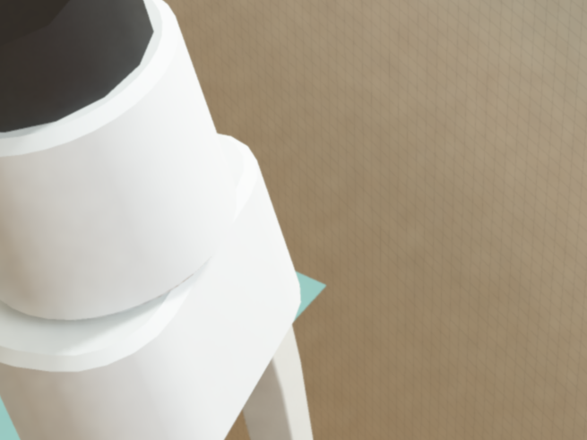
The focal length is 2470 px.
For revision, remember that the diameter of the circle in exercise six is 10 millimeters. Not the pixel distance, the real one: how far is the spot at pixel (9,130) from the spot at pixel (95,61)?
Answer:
roughly 27 millimeters
